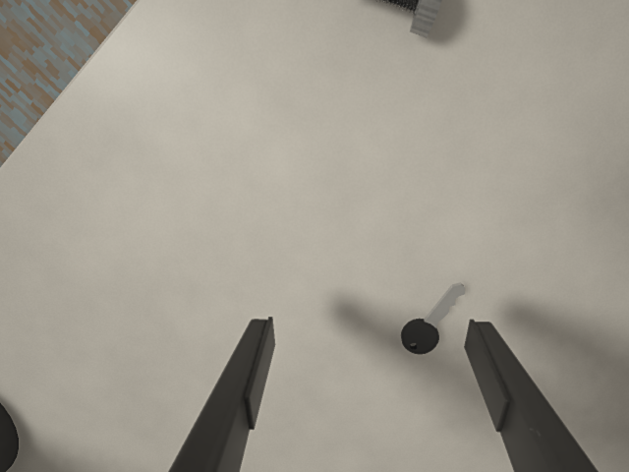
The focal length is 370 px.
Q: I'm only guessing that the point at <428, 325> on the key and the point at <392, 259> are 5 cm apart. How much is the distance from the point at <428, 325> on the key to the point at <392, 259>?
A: The straight-line distance between the point at <428, 325> on the key and the point at <392, 259> is 3.9 cm.
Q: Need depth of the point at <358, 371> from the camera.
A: Seen from the camera, the point at <358, 371> lies at a depth of 19.7 cm.
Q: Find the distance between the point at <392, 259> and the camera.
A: The depth of the point at <392, 259> is 17.5 cm.
